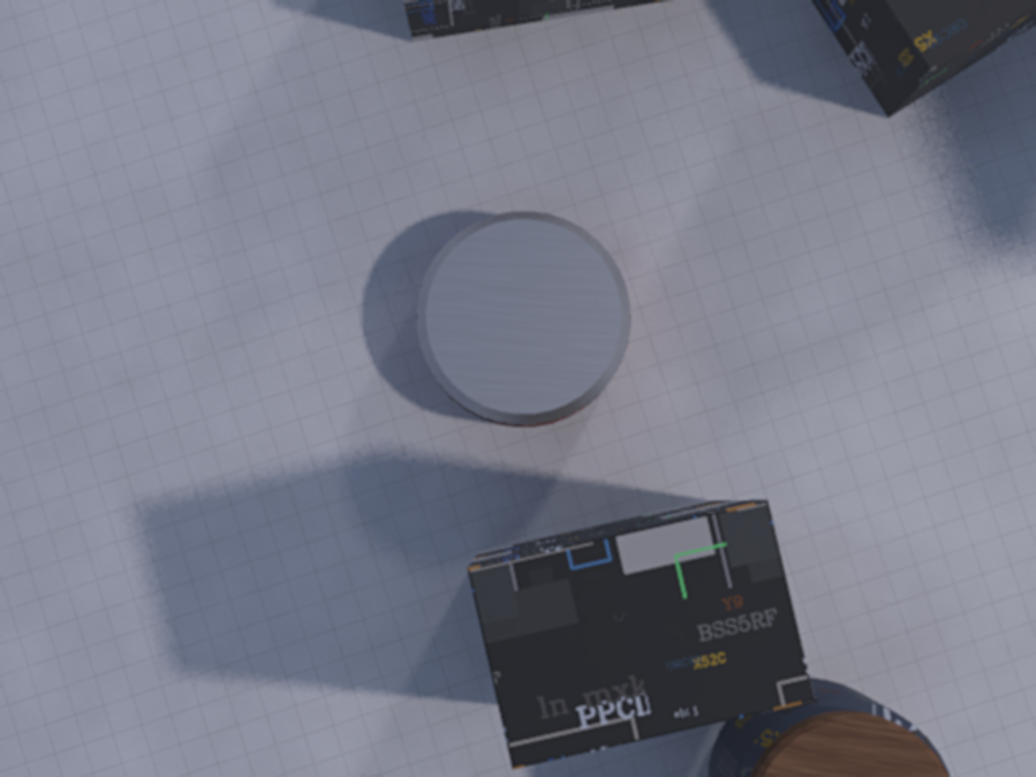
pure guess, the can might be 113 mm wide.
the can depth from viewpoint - 691 mm.
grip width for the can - 84 mm.
